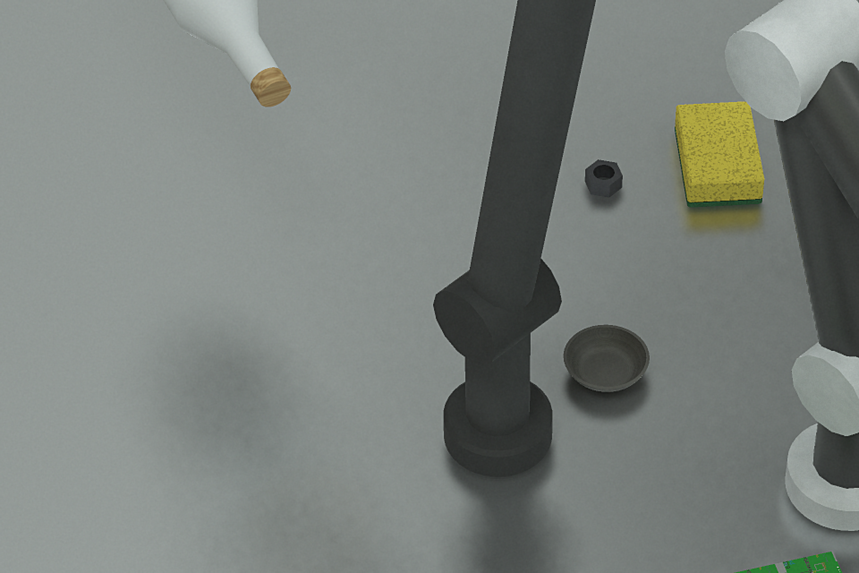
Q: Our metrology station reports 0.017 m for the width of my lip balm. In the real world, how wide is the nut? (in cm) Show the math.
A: Depth: about 256.9 cm
Opposite edges: (585, 175), (622, 181)
Apparent size = sqrt((622 - 585)^2 + (181 - 175)^2) = 37 px
Focal length: about 2660 px
Real size = depth * apparent size / focal length = 256.9 * 37 / 2660 = 3.6 cm
